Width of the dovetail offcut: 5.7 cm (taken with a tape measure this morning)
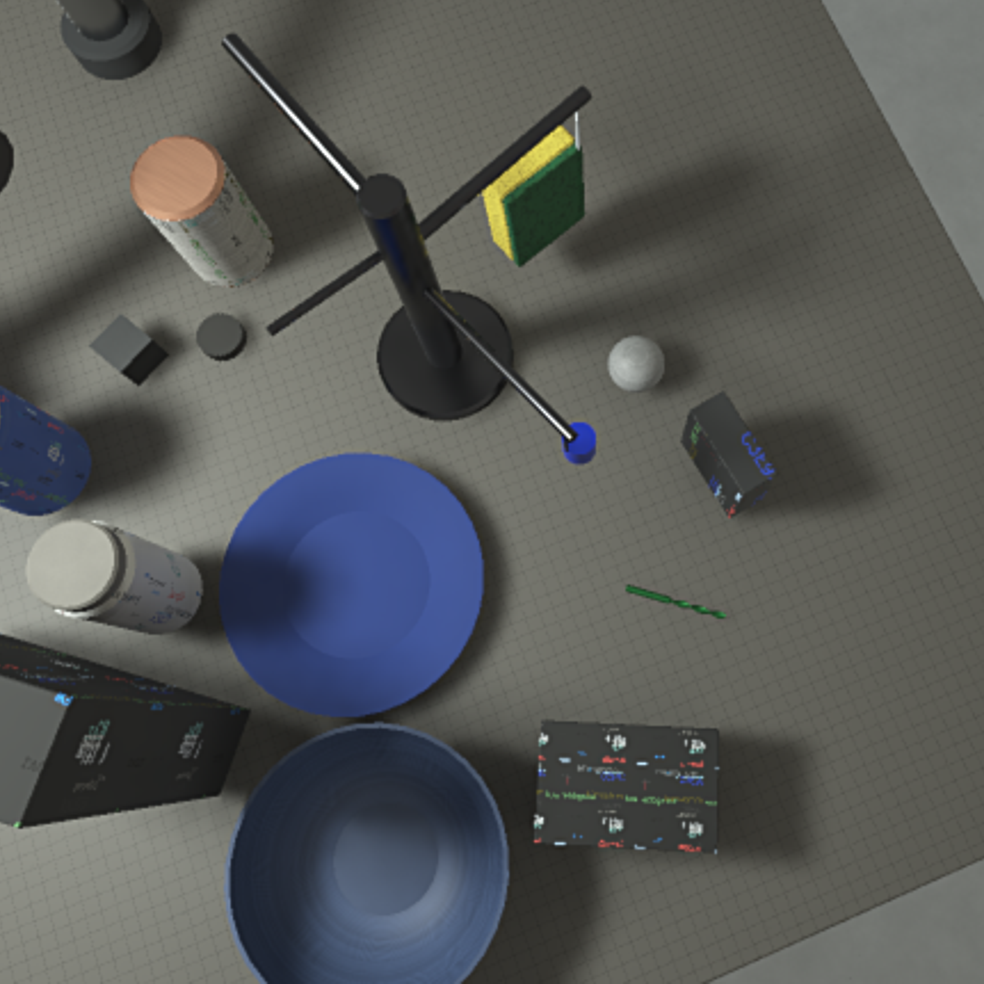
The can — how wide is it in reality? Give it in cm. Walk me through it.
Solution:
Distance ~ 75.3 cm
Endpoints: (168, 239), (238, 183)
Size in pixels = sqrt((238 - 168)**2 + (239 - 183)**2) = 90 px
Focal length ~ 1060 px
Physical size = distance * size in pixels / focal length = 75.3 * 90 / 1060 = 6.4 cm
